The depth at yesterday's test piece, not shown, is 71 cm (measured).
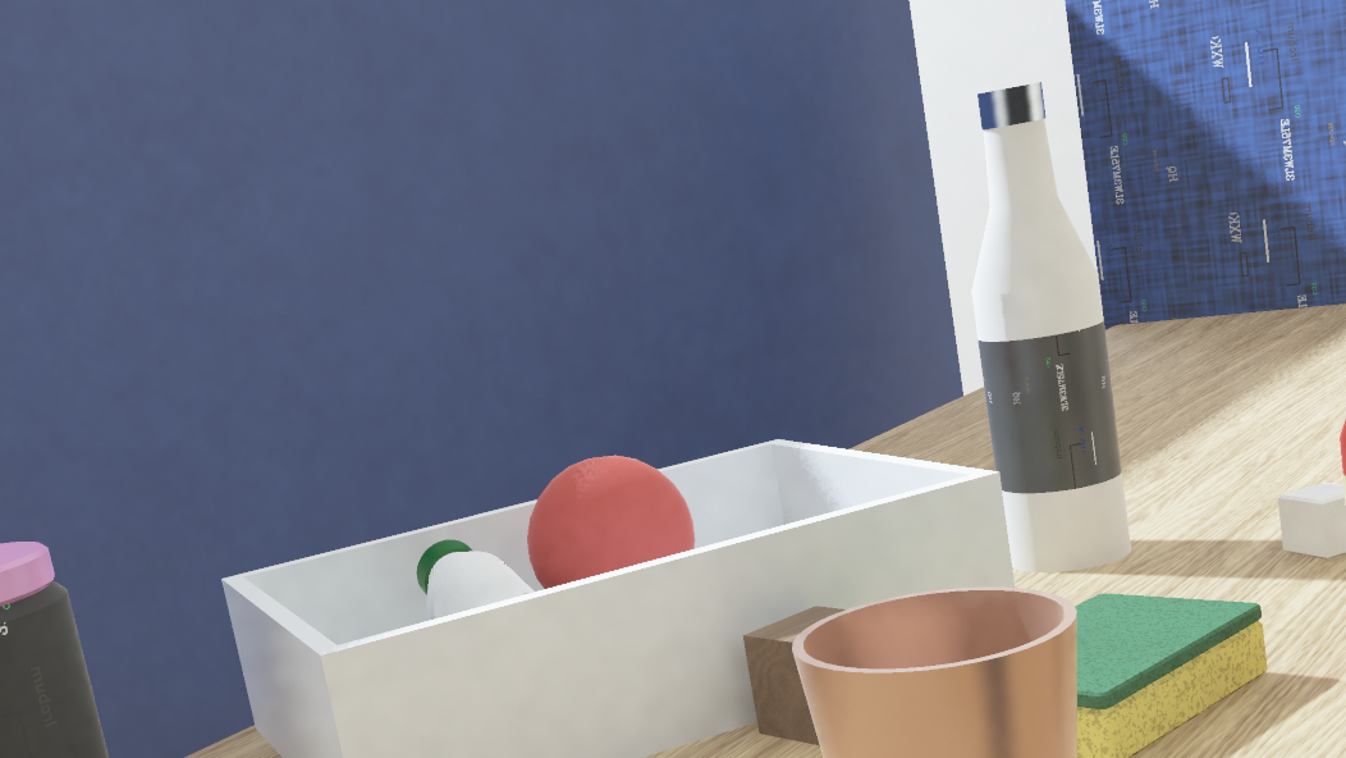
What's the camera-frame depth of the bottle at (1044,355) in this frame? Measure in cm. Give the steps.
True size ≈ 5.9 cm
Edges: (977, 336), (1103, 320)
Size in the image = √((1103 - 977)² + (336 - 320)²) = 127 px
Focal length ≈ 1790 px
Depth = focal length · true size / size in the image = 1790 · 5.9 / 127 = 83.2 cm
